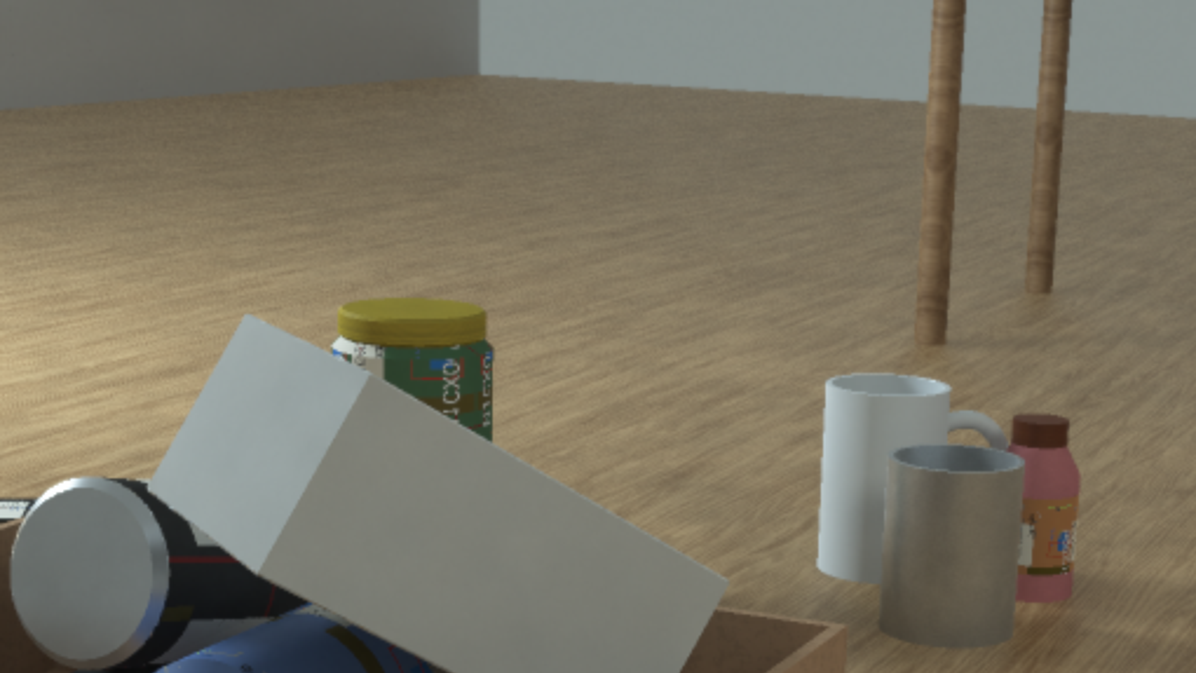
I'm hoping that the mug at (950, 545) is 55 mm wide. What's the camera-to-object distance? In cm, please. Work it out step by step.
Real span ≈ 6.7 cm
Endpoints: (882, 542), (1018, 549)
Apparent span = √((1018 - 882)² + (549 - 542)²) = 136 px
Focal length ≈ 2380 px
Depth = focal length × real span / apparent span = 2380 × 6.7 / 136 = 117.2 cm
